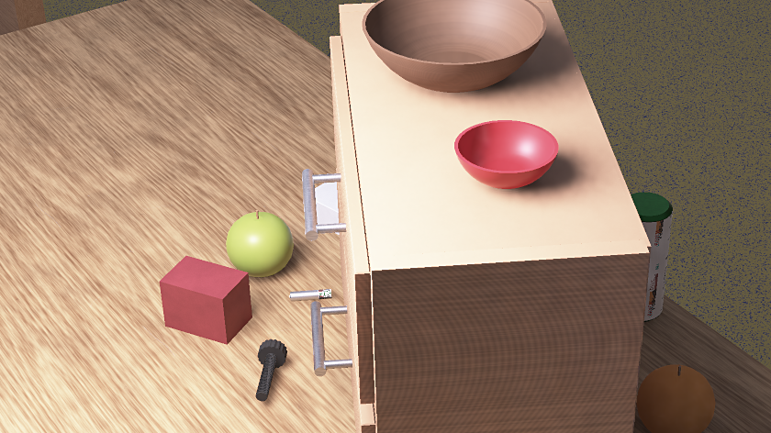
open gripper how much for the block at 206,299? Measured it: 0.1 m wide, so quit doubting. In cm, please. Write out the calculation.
Actual size ≈ 10.0 cm (from the question)
There's nothing to calculate: the width is 10.0 cm.
